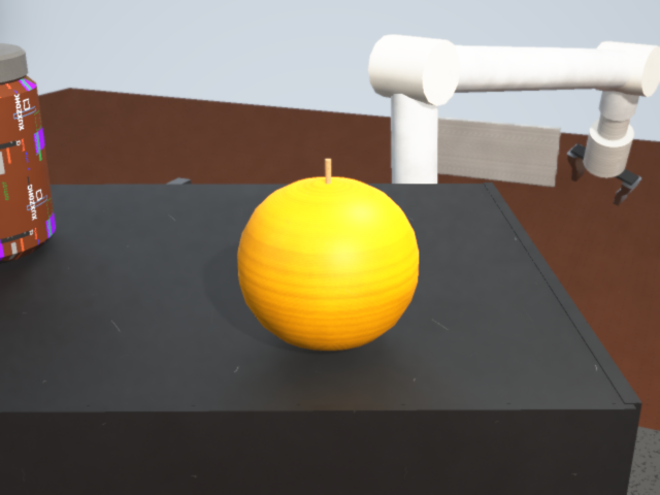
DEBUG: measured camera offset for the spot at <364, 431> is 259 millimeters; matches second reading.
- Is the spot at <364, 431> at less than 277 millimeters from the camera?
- Yes.
